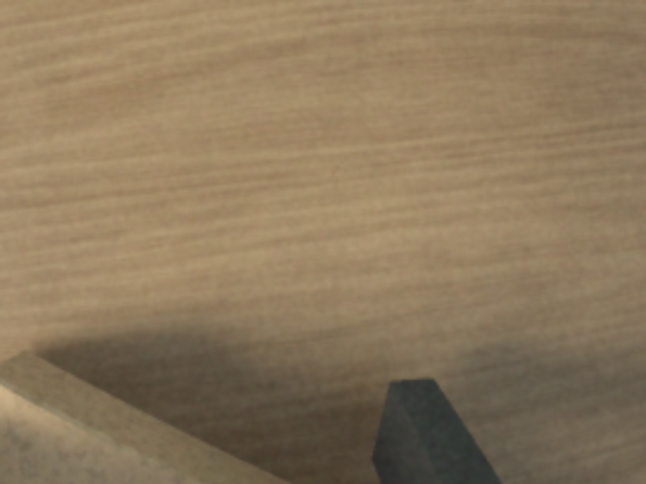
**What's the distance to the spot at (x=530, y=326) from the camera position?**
About 5.2 inches from the camera.

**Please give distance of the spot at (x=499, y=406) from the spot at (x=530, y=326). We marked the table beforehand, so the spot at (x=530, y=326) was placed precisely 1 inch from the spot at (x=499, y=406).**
I'll go with the given 1 inch.

